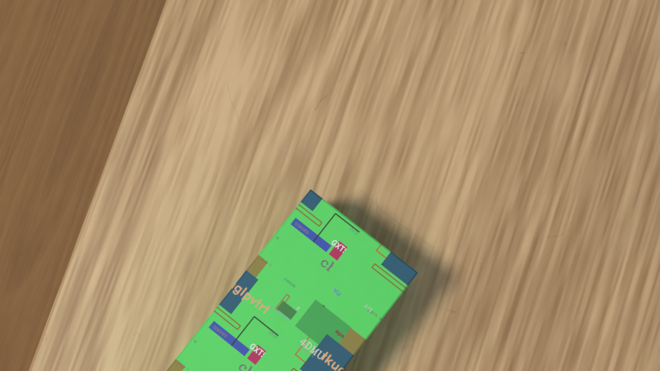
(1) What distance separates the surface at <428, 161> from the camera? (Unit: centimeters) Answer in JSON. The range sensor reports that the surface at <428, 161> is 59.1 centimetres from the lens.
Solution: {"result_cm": 59.1}
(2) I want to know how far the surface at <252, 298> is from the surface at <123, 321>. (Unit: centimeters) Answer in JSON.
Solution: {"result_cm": 9.9}
